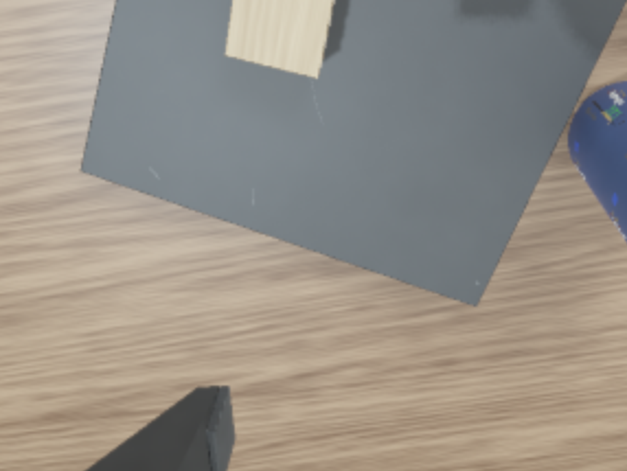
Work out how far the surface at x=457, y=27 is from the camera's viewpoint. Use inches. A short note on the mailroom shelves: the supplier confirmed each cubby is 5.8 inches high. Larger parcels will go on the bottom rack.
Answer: 14.6 inches
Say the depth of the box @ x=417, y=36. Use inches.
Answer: 14.7 inches
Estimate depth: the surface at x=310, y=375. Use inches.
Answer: 18.7 inches
